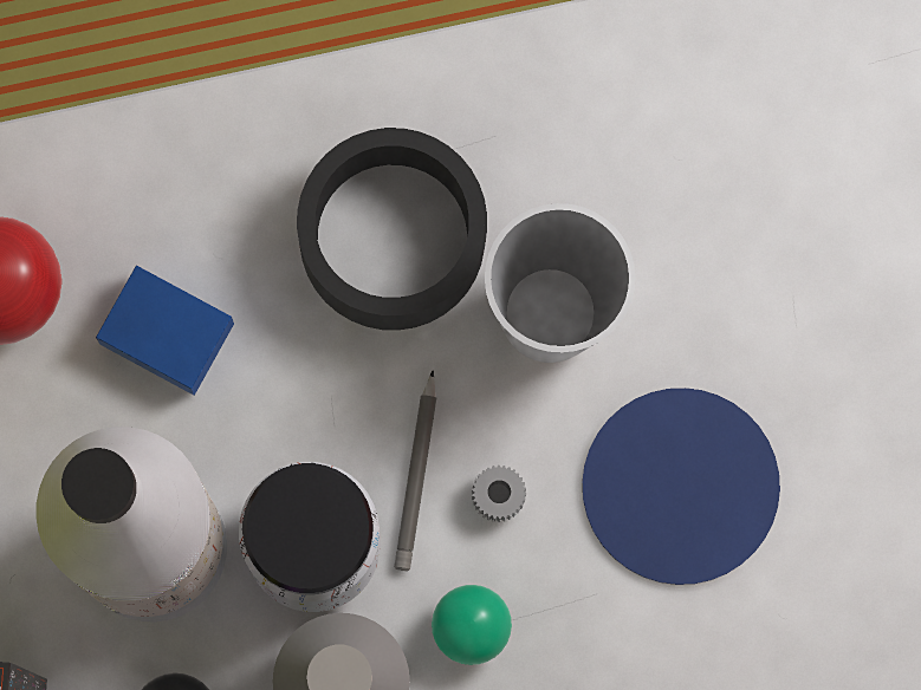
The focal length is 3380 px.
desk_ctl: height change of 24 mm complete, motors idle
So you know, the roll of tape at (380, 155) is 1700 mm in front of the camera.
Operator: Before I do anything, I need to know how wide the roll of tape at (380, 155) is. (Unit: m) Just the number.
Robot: 0.09
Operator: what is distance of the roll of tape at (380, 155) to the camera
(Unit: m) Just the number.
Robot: 1.7
